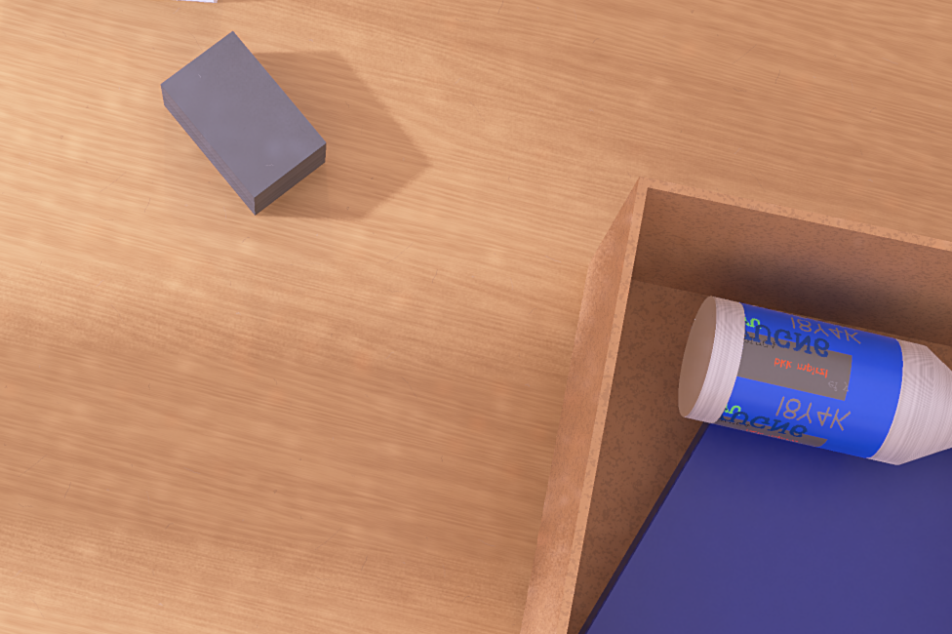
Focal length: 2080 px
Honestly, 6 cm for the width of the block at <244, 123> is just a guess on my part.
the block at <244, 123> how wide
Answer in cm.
That'd be about 5.4 cm.
